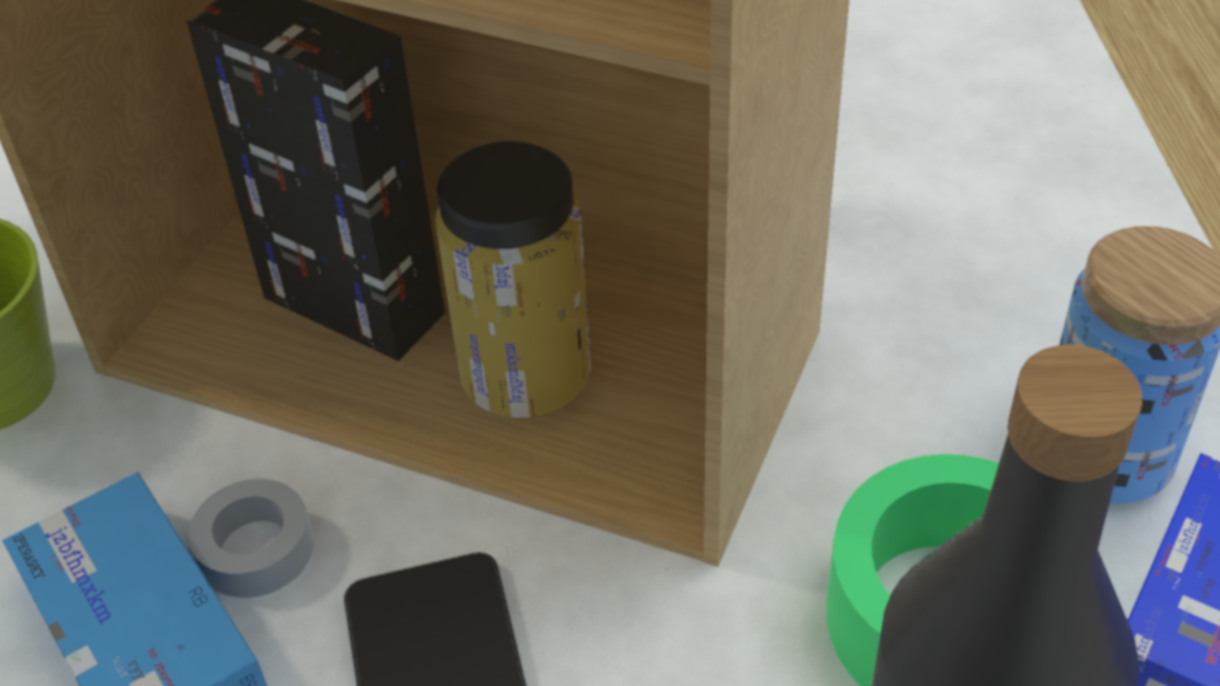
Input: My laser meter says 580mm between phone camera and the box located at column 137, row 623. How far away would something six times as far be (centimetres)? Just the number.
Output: 348
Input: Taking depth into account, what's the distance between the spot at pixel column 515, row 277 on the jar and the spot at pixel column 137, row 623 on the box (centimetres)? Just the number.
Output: 19.6
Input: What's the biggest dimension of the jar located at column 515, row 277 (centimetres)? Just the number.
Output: 12.4
